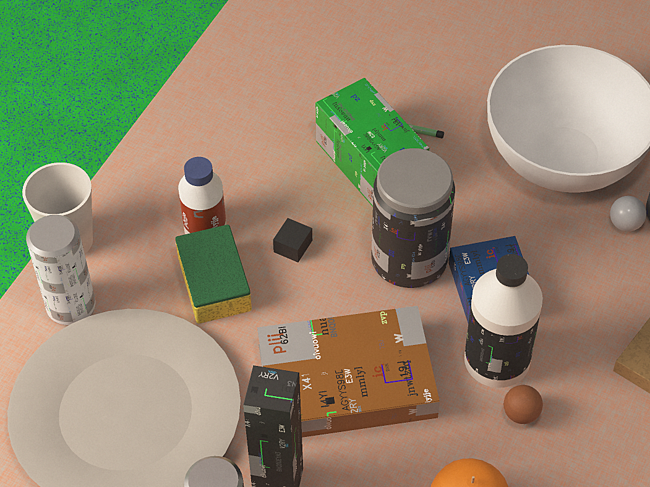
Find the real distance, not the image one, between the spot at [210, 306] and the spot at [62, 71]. ~133 cm
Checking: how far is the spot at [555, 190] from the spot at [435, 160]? ~19 cm
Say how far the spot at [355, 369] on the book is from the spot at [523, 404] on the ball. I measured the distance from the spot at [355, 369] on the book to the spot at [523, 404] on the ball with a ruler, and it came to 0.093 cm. About 17 cm, going by the photo. Is 0.093 cm a typo?
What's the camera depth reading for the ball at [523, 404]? ~150 cm
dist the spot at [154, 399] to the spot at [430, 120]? ~48 cm
